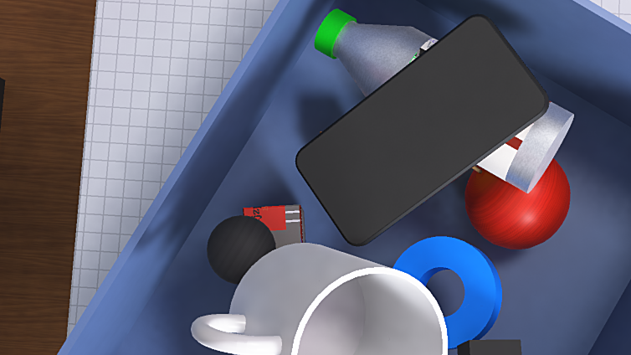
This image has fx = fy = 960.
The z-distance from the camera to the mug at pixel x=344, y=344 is 592mm.
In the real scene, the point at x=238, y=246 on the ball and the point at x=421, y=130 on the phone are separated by 128mm, point to point.
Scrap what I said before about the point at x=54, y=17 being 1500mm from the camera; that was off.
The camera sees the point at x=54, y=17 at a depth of 1495mm.
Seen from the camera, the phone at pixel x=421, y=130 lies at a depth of 571mm.
